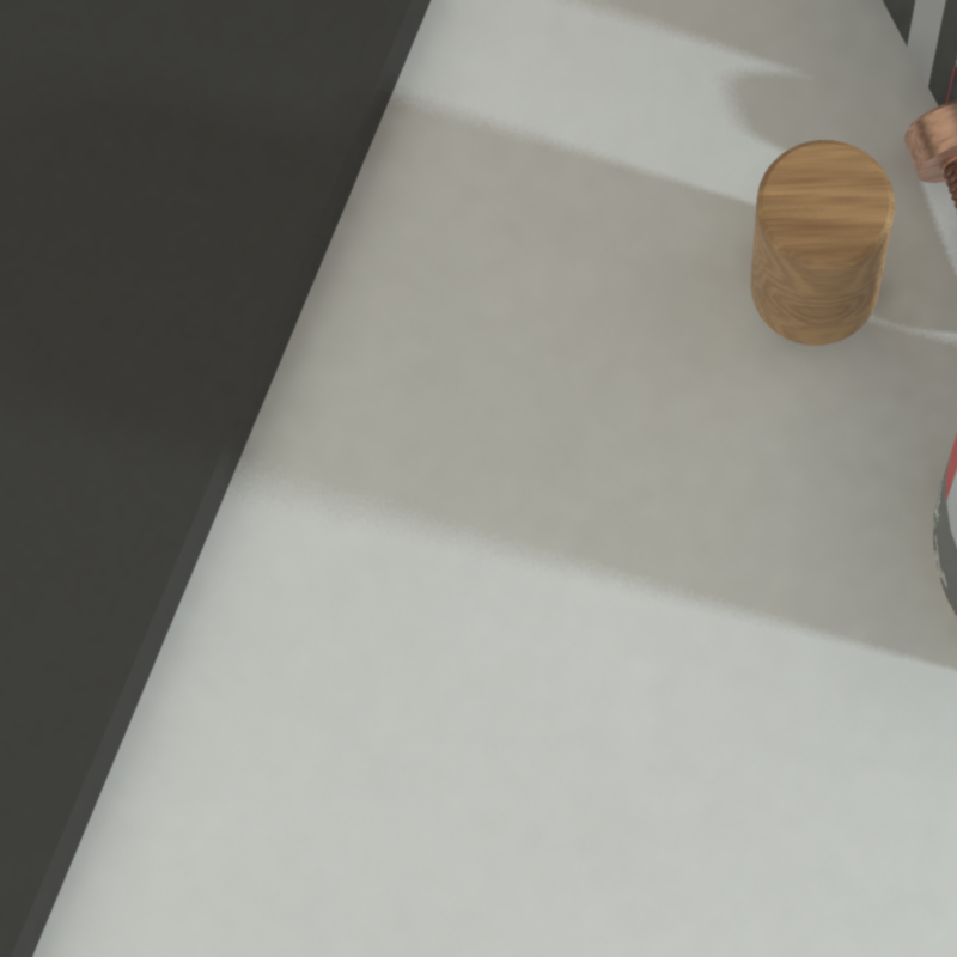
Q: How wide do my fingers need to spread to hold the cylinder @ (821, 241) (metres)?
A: 0.029 meters
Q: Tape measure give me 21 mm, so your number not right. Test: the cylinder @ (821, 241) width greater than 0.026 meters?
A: no
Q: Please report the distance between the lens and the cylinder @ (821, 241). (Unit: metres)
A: 0.486 meters
